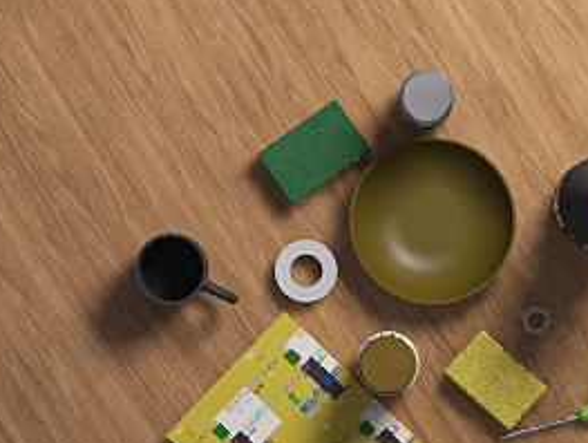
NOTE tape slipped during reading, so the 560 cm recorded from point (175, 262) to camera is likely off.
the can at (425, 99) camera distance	494 cm
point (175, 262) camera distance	508 cm
